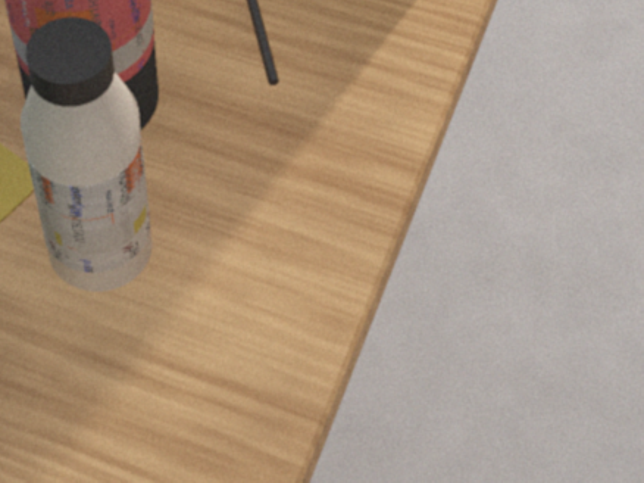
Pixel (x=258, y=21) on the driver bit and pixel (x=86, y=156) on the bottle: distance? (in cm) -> 18
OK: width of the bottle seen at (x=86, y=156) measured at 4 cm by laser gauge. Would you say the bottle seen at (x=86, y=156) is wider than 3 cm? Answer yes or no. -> yes
